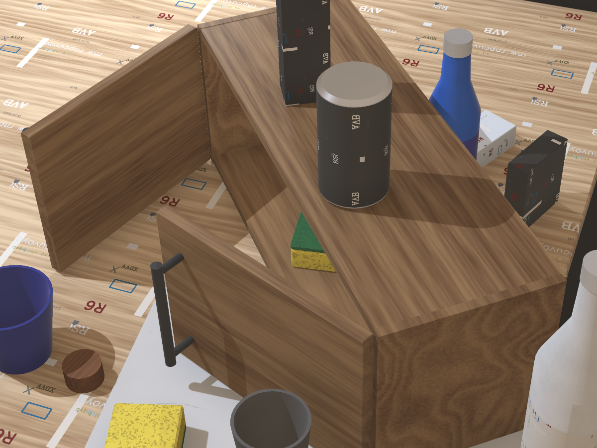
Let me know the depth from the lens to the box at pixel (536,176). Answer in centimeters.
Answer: Approx. 128.7 centimeters.
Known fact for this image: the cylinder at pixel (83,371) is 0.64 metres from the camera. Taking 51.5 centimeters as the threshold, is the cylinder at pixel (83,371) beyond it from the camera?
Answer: Yes.
